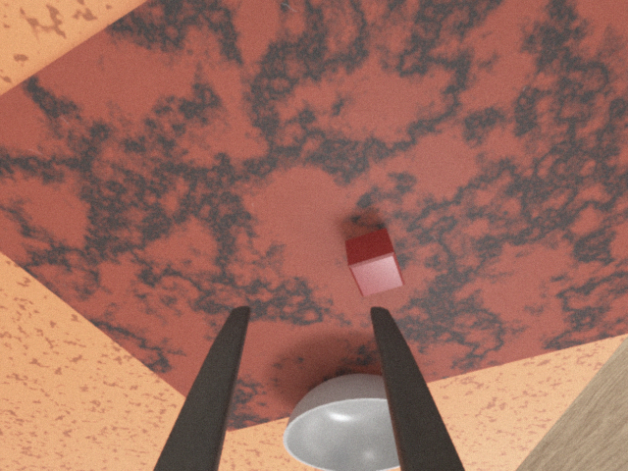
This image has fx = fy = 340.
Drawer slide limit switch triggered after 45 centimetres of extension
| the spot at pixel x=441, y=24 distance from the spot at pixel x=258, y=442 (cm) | 42.7 |
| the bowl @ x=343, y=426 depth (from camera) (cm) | 35 |
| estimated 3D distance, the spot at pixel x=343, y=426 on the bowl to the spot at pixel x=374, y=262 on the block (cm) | 23.2 |
